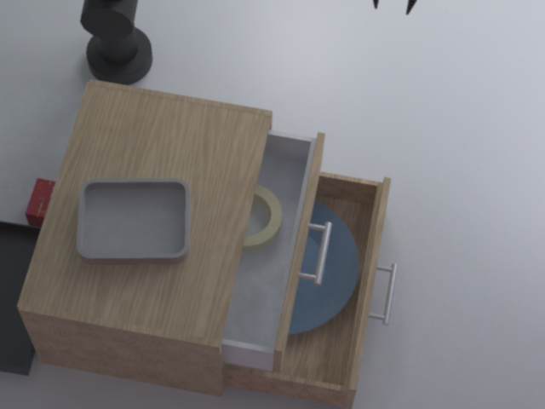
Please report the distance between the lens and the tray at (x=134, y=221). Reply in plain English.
The camera is separated from the tray at (x=134, y=221) by 178cm.
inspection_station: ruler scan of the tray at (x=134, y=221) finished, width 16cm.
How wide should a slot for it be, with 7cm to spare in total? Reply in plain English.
It works out to 23cm.
